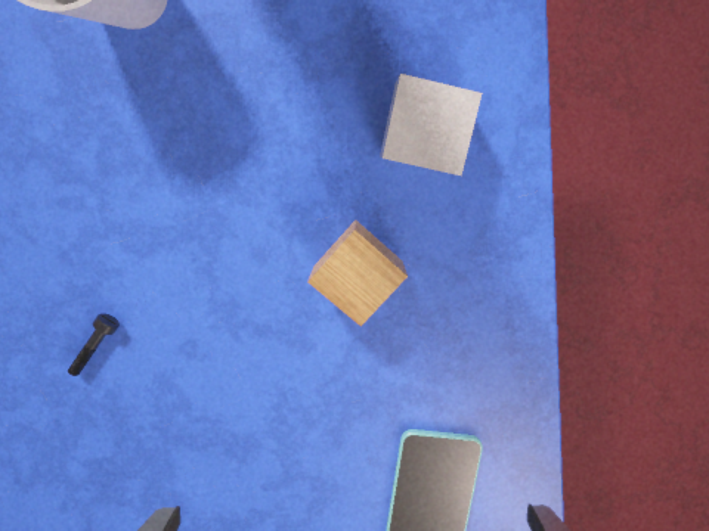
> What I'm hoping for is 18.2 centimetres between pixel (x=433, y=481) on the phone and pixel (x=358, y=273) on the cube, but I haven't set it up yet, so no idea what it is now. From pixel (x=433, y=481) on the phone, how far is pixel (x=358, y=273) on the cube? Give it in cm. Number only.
22.8
